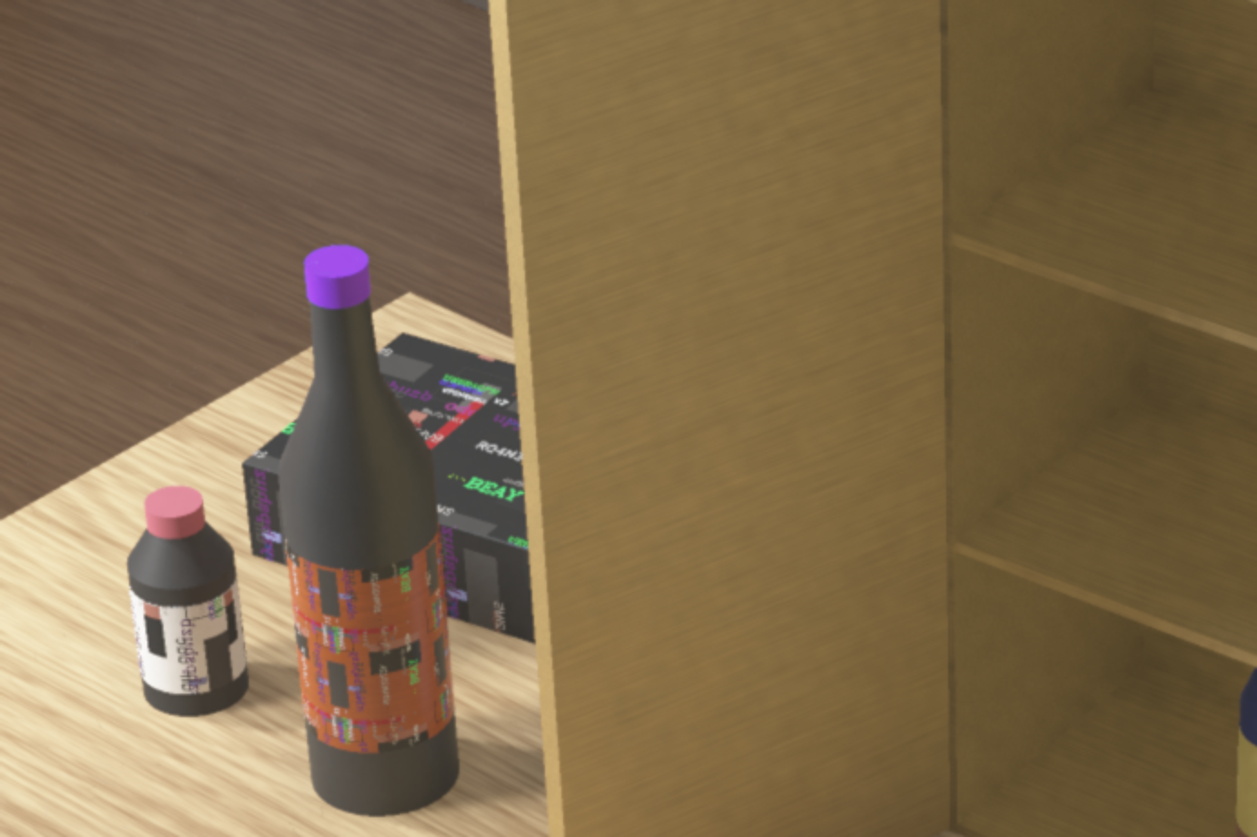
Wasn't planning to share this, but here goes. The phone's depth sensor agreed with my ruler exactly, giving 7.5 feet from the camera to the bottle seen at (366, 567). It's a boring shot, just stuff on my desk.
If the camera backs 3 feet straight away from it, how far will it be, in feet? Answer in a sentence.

It works out to 10.5 feet.

